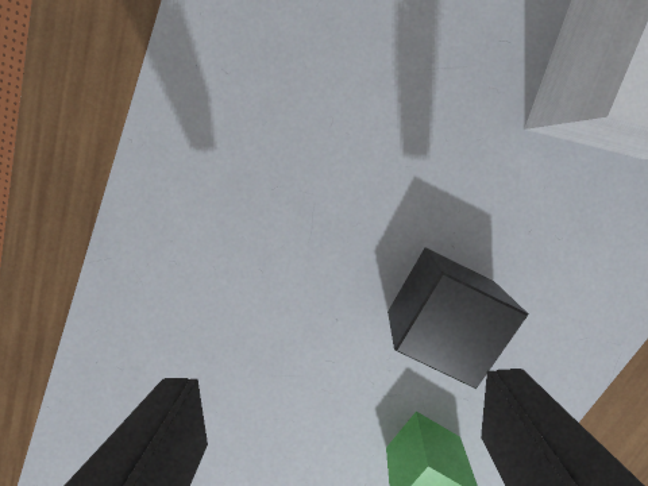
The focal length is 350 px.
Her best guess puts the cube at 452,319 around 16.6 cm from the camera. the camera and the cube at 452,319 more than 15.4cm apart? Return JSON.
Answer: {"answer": false}
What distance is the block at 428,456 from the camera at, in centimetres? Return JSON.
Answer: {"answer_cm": 15.8}
